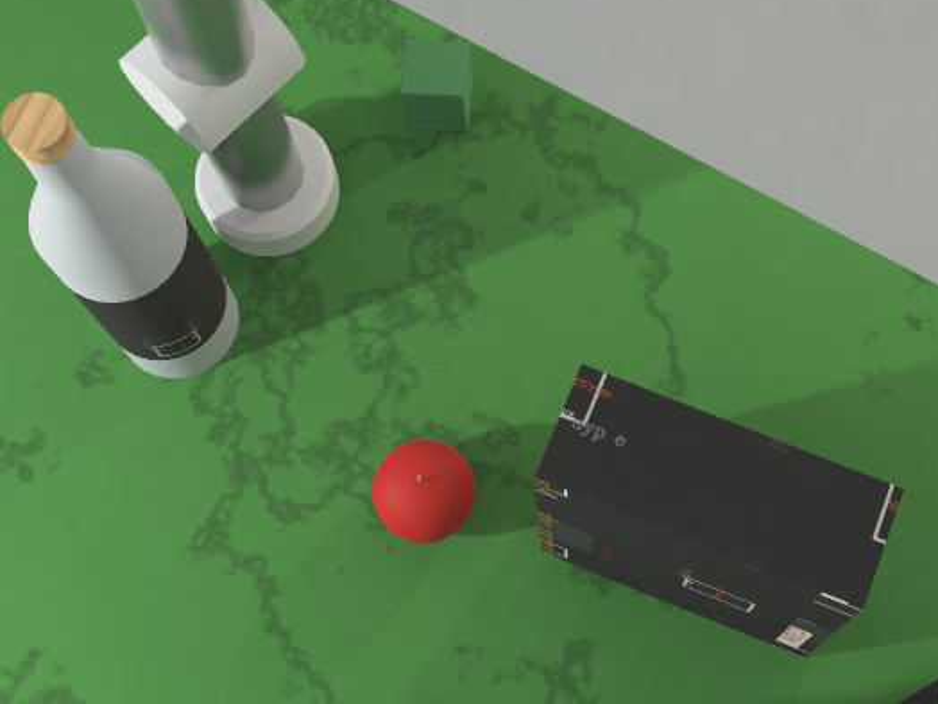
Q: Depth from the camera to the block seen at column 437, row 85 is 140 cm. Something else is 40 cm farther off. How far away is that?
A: 180 cm.
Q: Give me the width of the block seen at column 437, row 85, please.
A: Around 6.2 cm.
